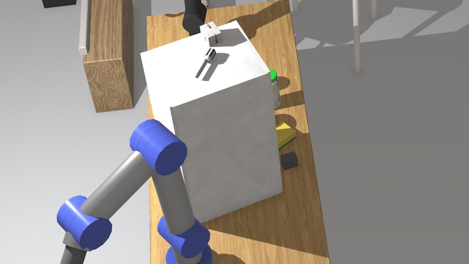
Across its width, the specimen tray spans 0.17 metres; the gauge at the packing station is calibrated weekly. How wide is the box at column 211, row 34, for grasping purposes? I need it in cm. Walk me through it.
Depth ≈ 326.3 cm
Opposite edges: (202, 37), (219, 30)
Size in the image = √((219 − 202)² + (37 − 30)²) = 18 px
Focal length ≈ 1110 px
Real size = depth × size in the image ÷ focal length = 326.3 × 18 ÷ 1110 = 5.3 cm
